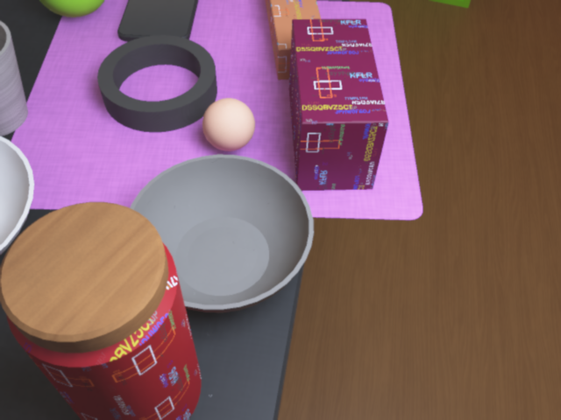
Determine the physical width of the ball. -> 0.041 m
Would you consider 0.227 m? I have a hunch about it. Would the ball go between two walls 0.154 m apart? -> yes
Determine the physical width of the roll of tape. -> 0.098 m
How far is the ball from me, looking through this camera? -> 0.451 m
